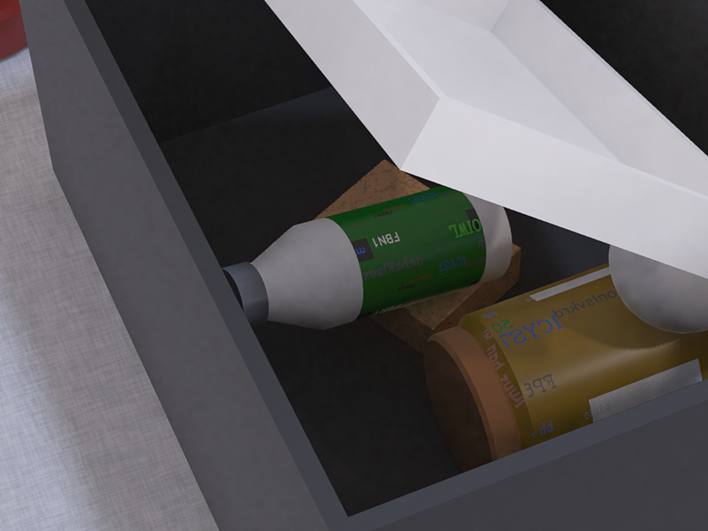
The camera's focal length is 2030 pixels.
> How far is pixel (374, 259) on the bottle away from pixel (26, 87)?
About 29.4 centimetres.
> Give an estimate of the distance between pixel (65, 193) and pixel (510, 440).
About 30.9 centimetres.
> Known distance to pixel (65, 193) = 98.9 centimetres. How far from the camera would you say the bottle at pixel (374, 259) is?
About 85.6 centimetres.
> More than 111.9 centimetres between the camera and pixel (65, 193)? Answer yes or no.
No.
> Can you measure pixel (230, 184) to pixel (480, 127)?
About 33.8 centimetres.
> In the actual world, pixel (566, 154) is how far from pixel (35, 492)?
About 32 centimetres.
